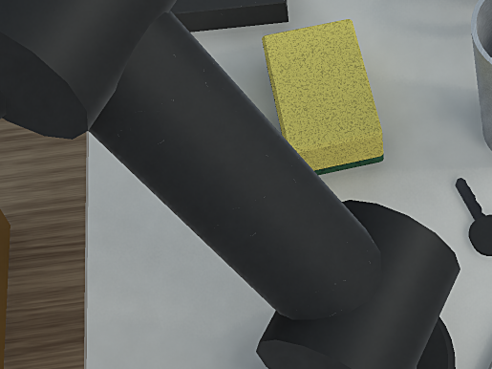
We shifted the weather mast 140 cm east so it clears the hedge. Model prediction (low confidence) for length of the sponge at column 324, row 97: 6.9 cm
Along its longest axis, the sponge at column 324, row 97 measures 9.6 cm.
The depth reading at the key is 74.3 cm.
